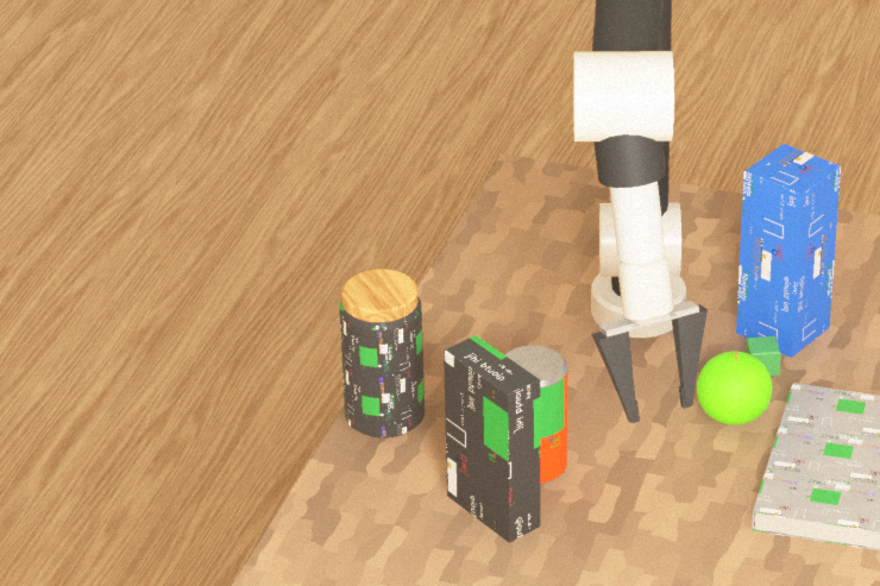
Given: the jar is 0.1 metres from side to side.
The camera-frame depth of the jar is 3.55 metres.
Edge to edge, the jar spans 0.1 metres.
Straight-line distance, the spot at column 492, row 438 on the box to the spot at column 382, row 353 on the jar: 0.23 metres.
